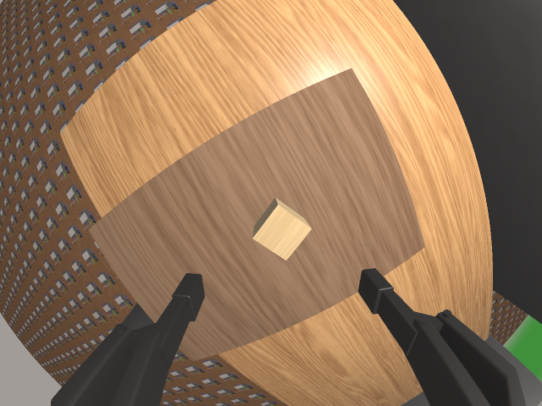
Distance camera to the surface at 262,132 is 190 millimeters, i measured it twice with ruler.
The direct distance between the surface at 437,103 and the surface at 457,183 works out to 98 millimeters.
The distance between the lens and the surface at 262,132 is 190 millimeters.
